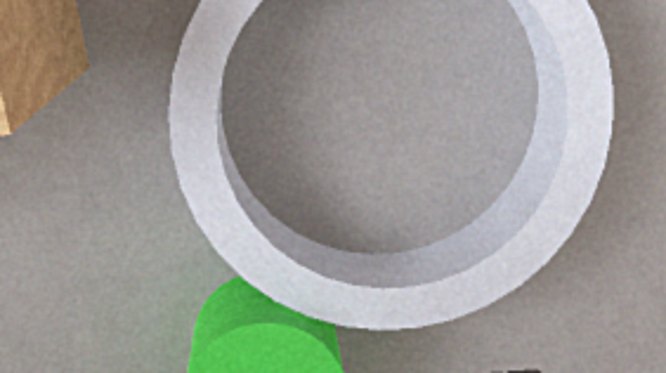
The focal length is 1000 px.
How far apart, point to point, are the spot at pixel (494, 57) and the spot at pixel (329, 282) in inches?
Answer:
Straight line: 2.6 in.
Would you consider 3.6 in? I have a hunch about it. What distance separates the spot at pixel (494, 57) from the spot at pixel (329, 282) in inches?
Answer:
My estimate is 2.6 in.
